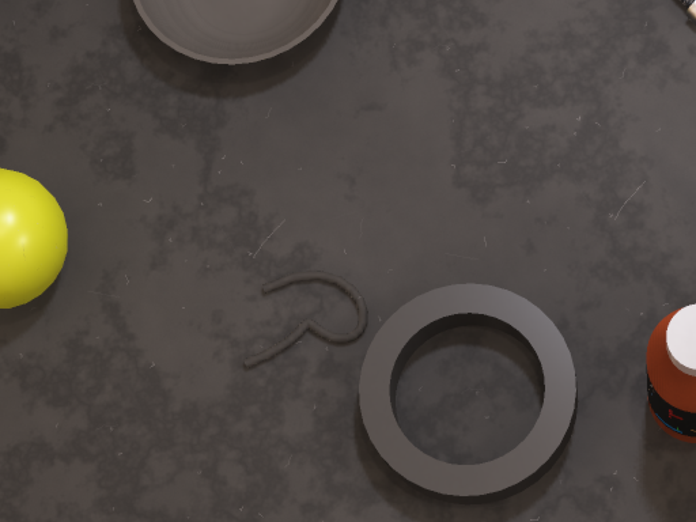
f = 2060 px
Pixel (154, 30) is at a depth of 1071mm.
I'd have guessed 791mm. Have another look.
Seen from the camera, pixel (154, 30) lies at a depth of 1071mm.
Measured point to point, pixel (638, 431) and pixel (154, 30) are 323mm apart.
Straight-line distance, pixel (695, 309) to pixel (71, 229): 348mm.
